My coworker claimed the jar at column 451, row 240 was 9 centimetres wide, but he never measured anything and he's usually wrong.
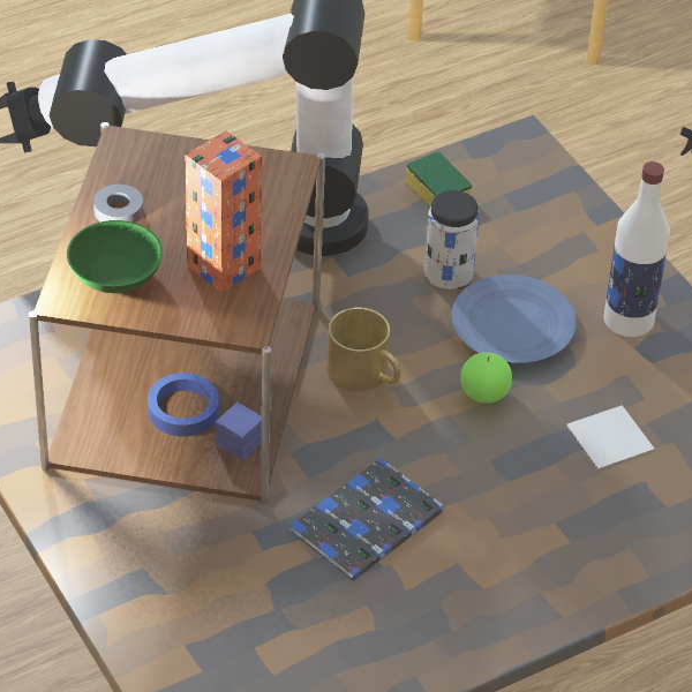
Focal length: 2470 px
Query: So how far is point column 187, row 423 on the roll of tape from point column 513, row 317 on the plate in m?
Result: About 0.54 m.
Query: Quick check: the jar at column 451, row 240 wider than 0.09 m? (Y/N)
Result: N.
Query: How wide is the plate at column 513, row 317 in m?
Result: About 0.18 m.
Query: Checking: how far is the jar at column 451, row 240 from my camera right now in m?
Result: About 3.67 m.
